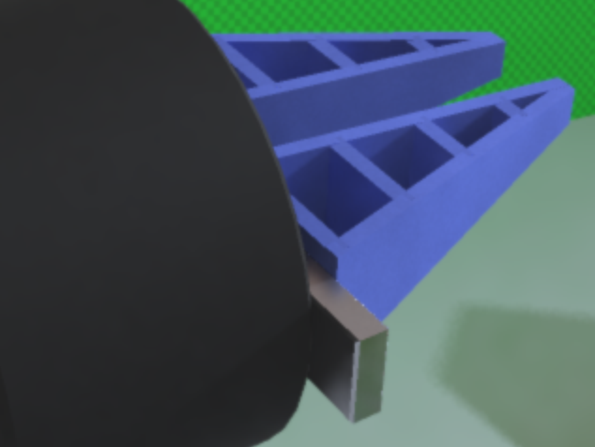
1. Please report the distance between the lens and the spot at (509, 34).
3.644 meters
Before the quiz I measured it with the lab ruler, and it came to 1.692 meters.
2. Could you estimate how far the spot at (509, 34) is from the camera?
1.692 meters
